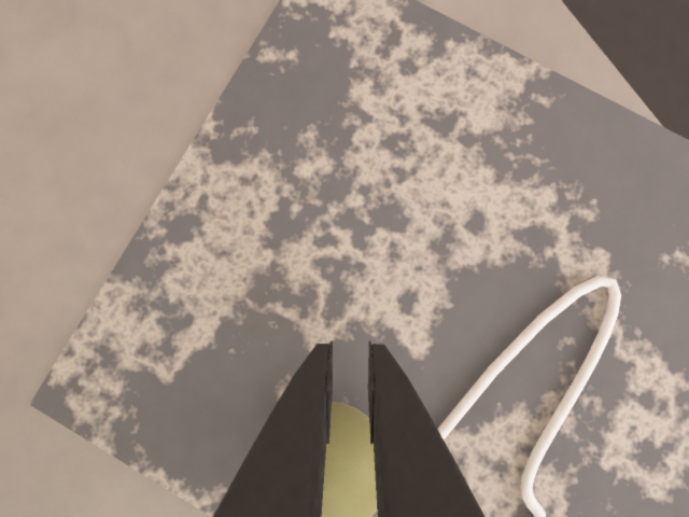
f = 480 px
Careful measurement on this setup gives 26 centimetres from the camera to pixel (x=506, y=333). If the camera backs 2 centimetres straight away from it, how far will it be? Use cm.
28 centimetres
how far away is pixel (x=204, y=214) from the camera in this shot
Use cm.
27 centimetres
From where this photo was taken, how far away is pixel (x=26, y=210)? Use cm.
27 centimetres
